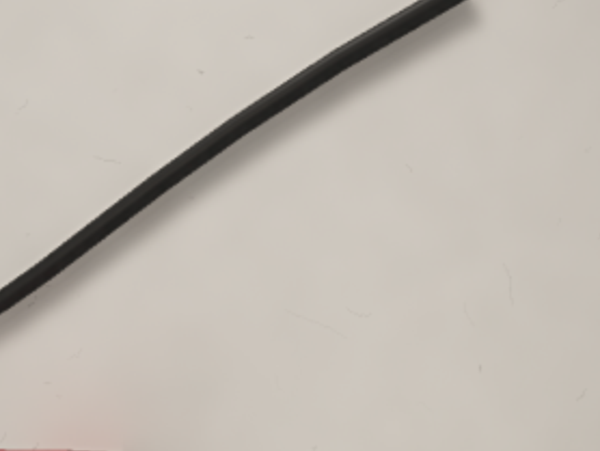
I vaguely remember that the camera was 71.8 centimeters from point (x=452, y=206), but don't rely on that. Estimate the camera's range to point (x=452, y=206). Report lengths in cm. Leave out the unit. 24.8
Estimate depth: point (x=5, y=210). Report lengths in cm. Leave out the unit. 28.5
